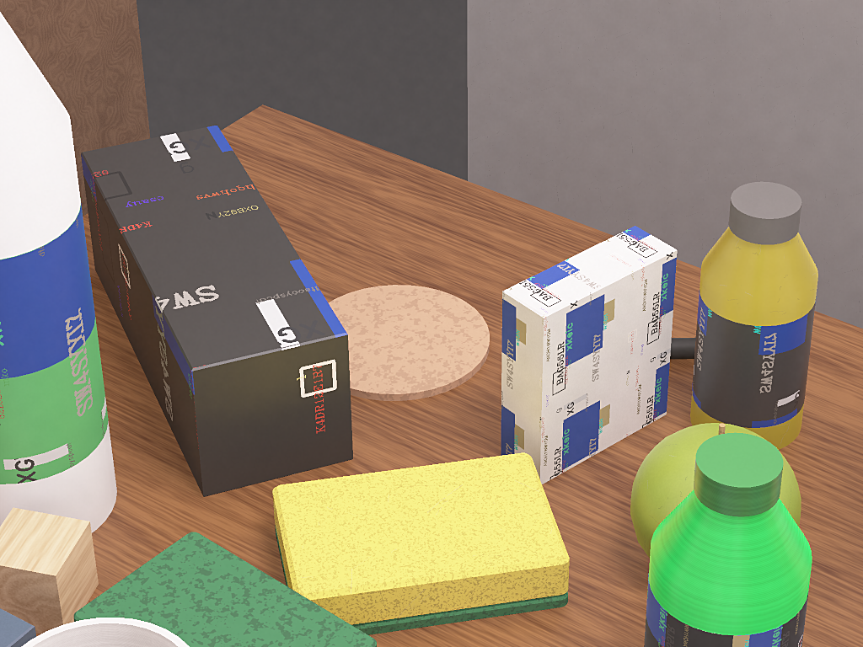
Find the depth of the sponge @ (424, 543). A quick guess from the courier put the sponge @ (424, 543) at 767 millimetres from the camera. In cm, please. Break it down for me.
Physical size ≈ 11.3 cm
Endpoints: (282, 565), (557, 528)
Size in pixels = sqrt((557 - 282)^2 + (565 - 528)^2) = 277 px
Focal length ≈ 2130 px
Depth = focal length * physical size / size in pixels = 2130 * 11.3 / 277 = 86.9 cm
